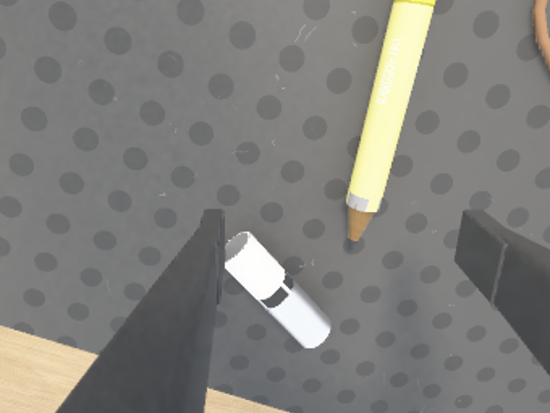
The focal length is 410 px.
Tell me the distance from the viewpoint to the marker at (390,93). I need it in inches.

7 inches

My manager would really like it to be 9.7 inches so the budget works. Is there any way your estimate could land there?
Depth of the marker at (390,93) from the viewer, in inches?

7 inches

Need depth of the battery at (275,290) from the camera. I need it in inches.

8.3 inches

